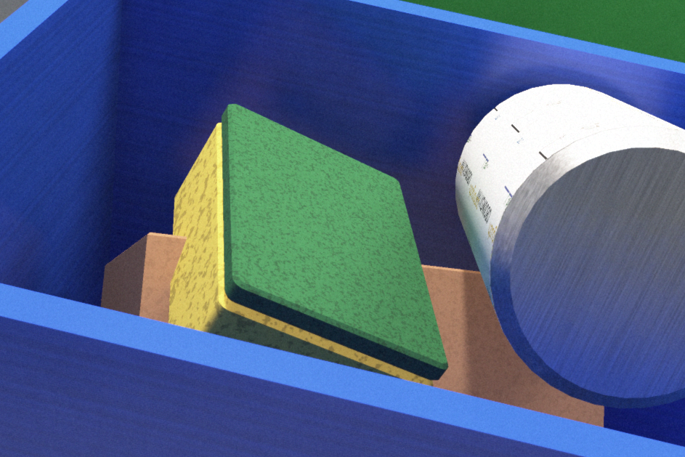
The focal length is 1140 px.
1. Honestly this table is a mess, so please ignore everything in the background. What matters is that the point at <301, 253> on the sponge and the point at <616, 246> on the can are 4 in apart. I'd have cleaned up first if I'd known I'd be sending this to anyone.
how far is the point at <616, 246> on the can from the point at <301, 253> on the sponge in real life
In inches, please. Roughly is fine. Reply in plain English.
Straight-line distance, the point at <301, 253> on the sponge to the point at <616, 246> on the can: 4 in.
